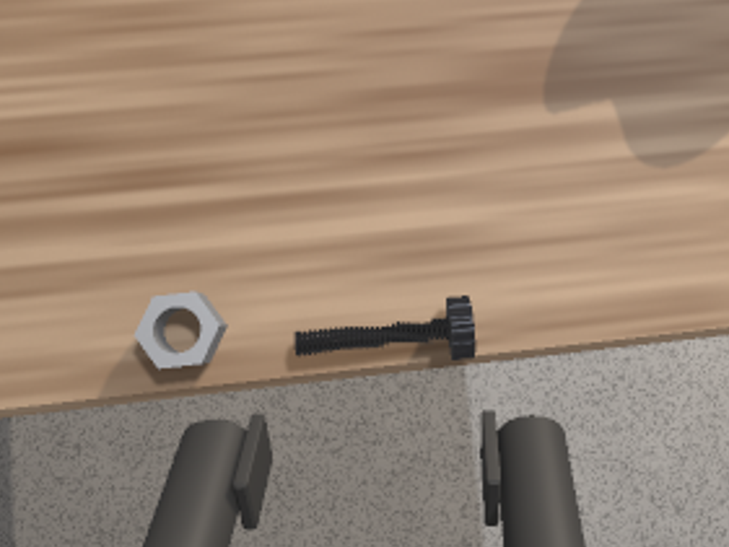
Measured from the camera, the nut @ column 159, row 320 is 179 mm away.
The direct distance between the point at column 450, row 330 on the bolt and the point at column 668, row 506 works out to 836 mm.
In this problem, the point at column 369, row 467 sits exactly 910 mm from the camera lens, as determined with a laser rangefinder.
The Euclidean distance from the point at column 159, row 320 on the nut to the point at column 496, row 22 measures 108 mm.
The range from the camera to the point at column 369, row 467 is 910 mm.
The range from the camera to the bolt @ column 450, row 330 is 173 mm.
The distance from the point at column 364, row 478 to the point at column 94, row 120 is 772 mm.
